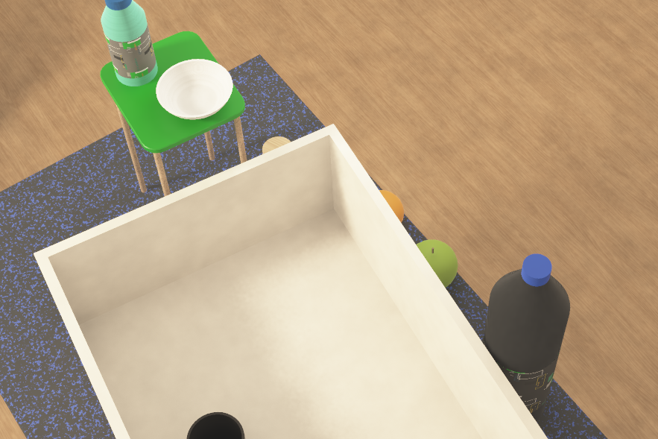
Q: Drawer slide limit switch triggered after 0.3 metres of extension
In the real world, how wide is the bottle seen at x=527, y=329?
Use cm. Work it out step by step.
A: Distance from the camera: about 125.9 cm
Endpoints: (486, 324), (561, 343)
Span in pixels = sqrt((561 - 486)^2 + (343 - 324)^2) = 77 px
Focal length: about 1160 px
Real span = distance from the camera * span in pixels / focal length = 125.9 * 77 / 1160 = 8.4 cm
